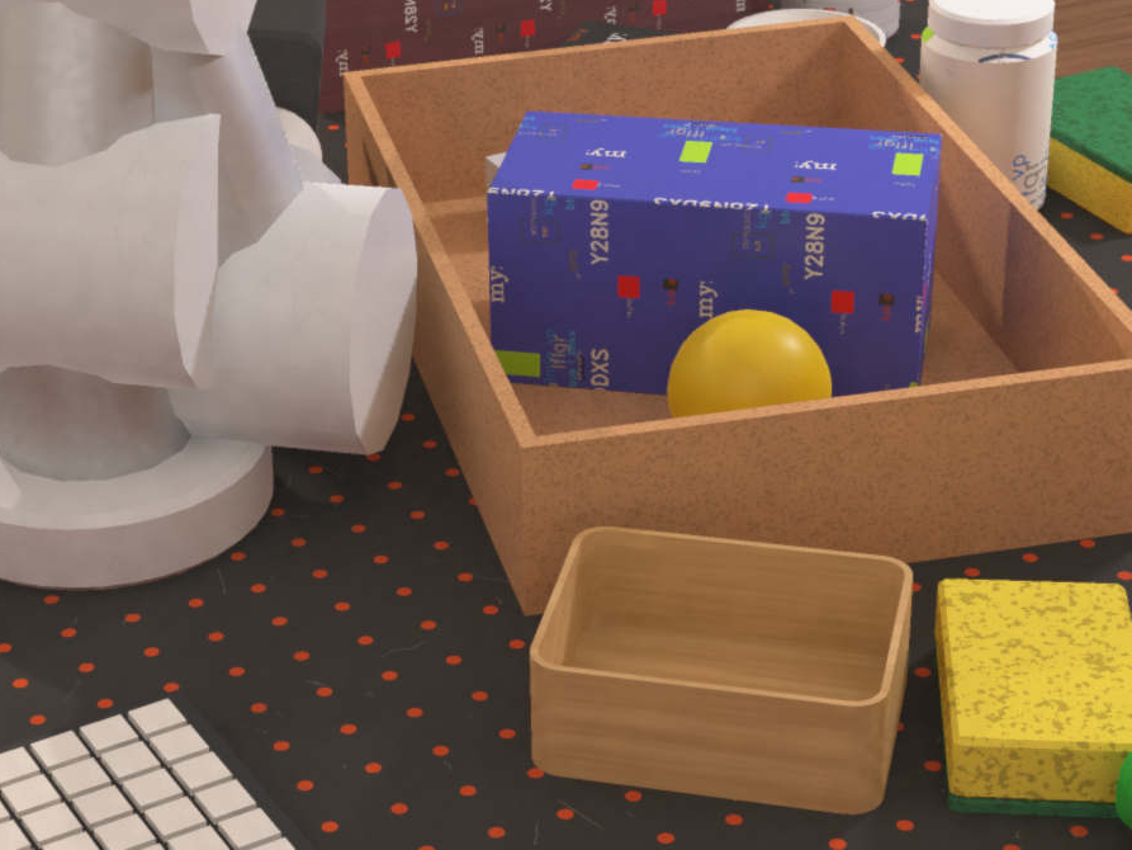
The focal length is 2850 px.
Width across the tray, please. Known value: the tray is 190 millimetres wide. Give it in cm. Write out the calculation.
Real span = 19.0 cm (your figure)
Answer: 19.0 cm
